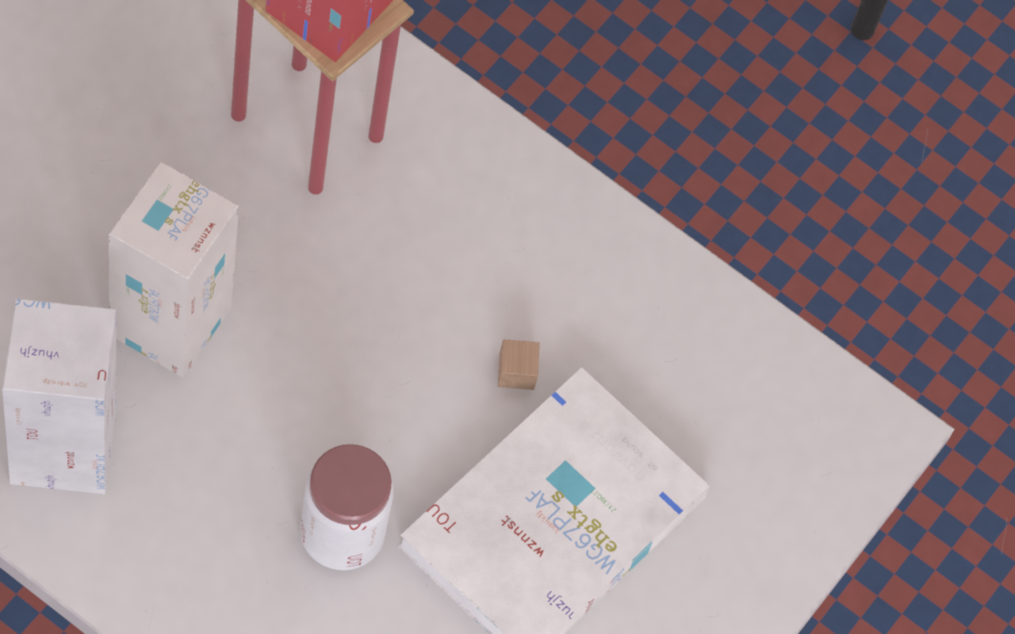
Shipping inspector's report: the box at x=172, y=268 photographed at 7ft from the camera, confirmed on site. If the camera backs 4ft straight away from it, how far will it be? 11ft.
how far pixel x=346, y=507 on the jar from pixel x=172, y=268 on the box About 0.6ft.
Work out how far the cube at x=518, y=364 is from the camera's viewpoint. About 7.5ft.
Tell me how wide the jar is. About 0.2ft.
